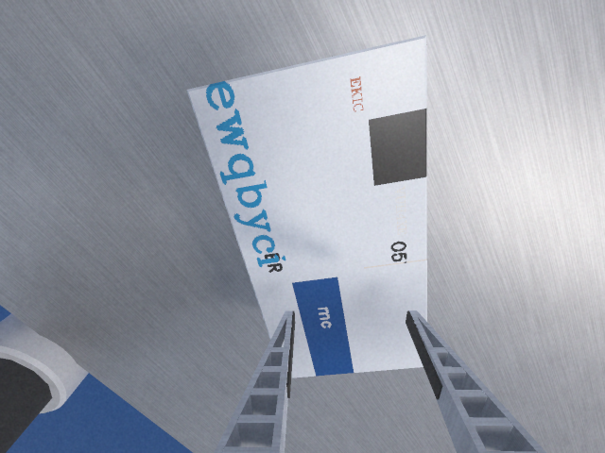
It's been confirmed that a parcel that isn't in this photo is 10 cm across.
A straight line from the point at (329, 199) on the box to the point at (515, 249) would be 14.6 cm long.
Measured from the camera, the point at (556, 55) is 13.5 cm away.
